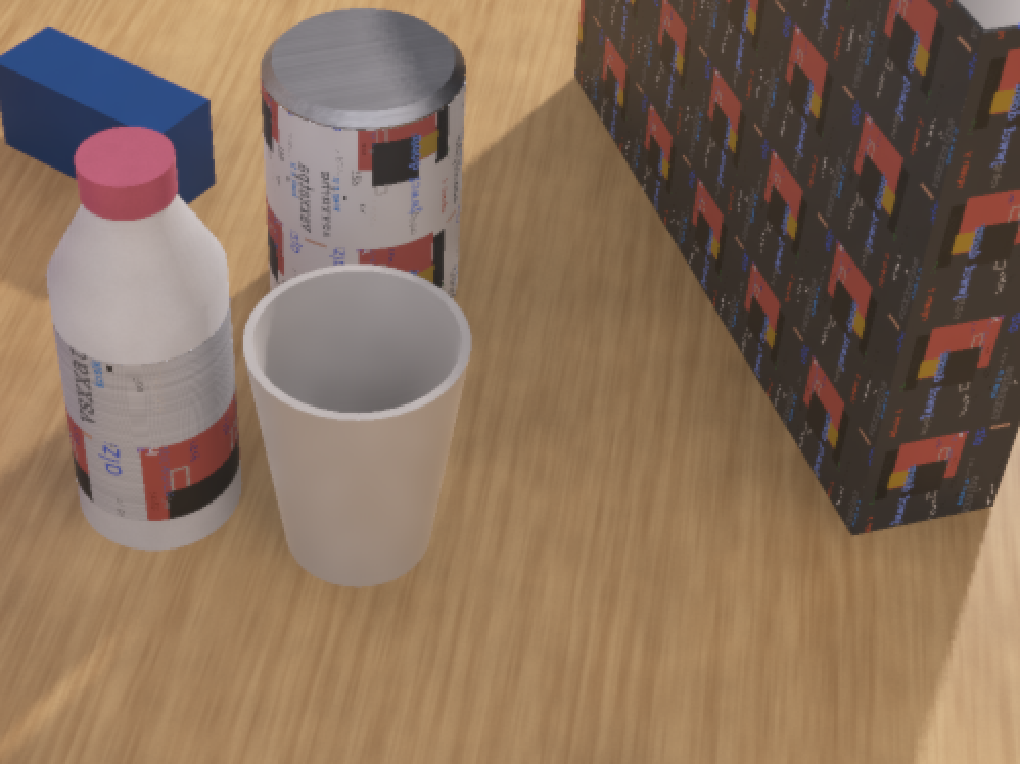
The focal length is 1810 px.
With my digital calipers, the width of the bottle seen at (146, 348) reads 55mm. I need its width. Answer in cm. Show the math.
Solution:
Physical size ≈ 5.5 cm (given)
So the width is 5.5 cm.
